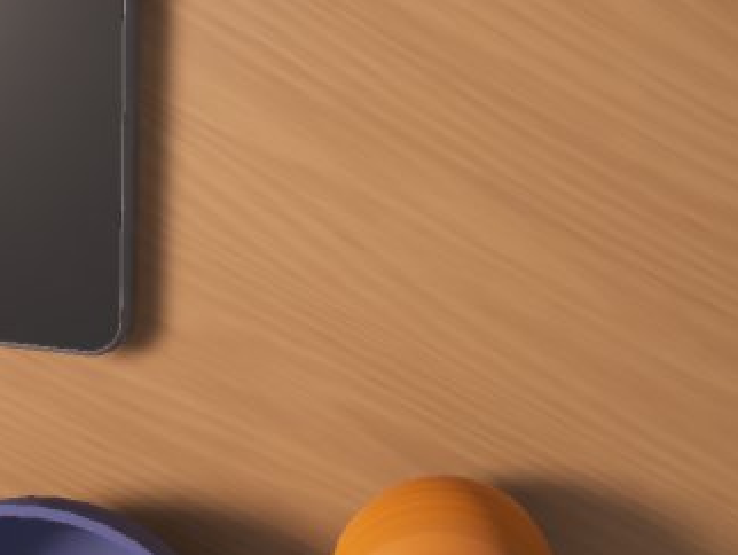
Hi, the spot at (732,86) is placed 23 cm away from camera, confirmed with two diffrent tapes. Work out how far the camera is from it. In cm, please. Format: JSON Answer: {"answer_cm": 23}
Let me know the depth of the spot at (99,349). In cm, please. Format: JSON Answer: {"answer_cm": 25.6}
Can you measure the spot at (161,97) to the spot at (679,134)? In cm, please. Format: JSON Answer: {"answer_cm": 11.3}
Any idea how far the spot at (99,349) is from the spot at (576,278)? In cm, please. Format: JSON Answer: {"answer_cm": 10.9}
